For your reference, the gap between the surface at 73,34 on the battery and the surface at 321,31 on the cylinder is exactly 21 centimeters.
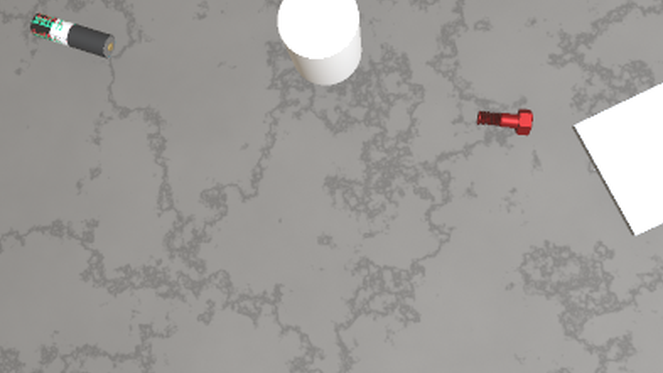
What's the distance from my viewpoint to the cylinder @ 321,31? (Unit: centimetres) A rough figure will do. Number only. 44
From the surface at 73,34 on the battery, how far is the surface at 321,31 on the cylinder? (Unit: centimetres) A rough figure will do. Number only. 21
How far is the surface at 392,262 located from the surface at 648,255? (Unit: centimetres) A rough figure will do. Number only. 18
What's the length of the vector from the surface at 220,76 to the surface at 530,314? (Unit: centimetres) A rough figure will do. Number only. 29
